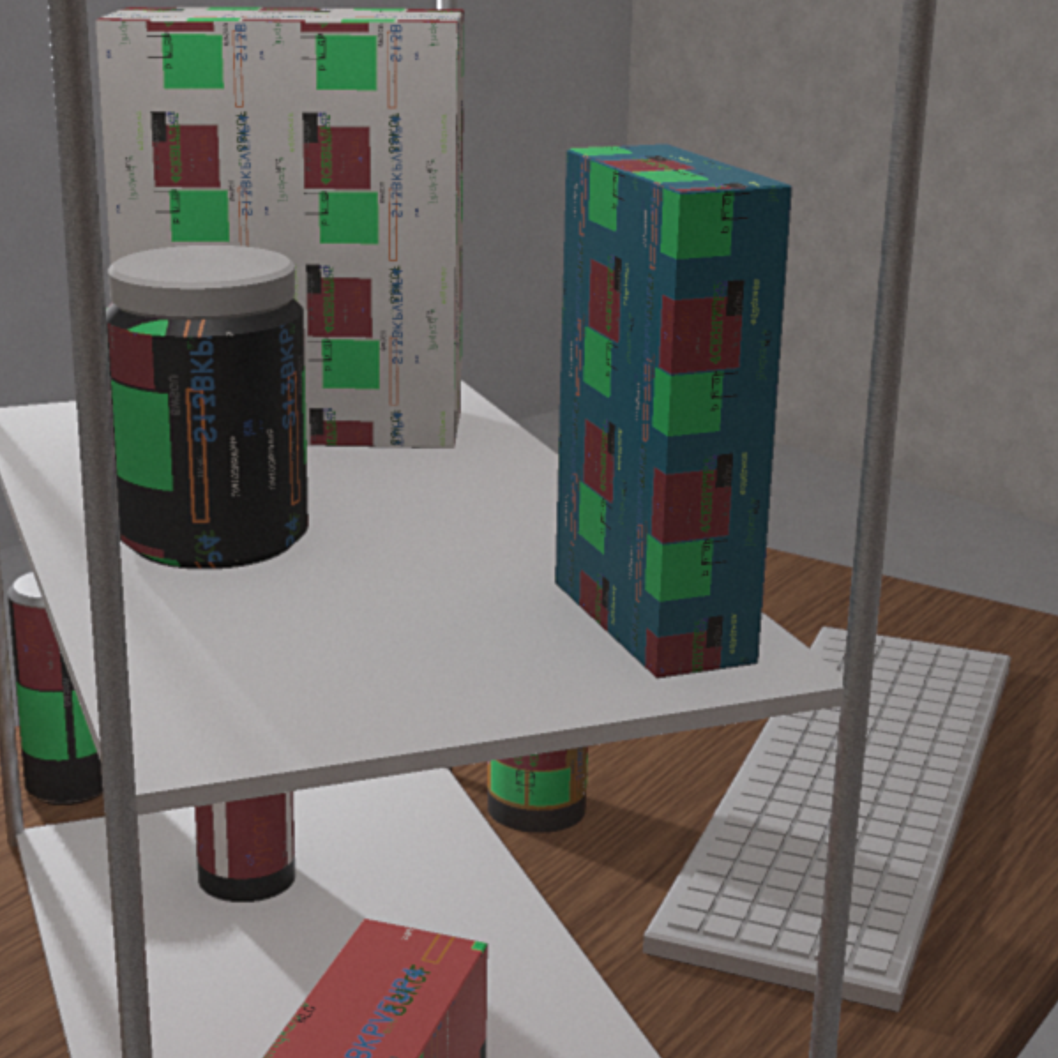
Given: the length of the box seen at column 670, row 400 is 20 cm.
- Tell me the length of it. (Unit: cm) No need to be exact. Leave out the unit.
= 20
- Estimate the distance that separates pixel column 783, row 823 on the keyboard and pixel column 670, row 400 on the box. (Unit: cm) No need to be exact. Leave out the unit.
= 52
